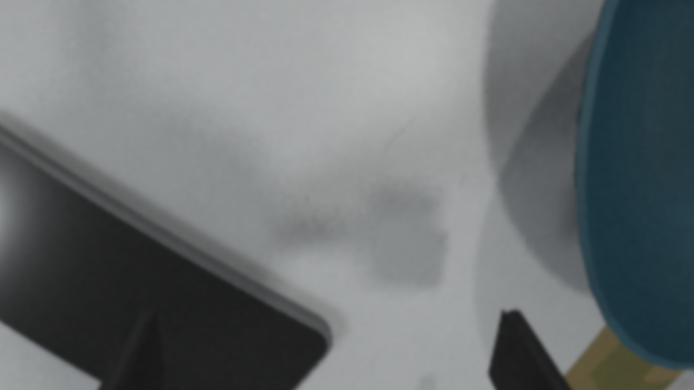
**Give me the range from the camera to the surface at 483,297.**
Roughly 19.9 cm

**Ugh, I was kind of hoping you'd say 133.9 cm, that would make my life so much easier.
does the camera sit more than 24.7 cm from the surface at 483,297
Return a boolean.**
False

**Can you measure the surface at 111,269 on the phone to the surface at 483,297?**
Roughly 13.8 cm

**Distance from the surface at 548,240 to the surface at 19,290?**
Roughly 20 cm

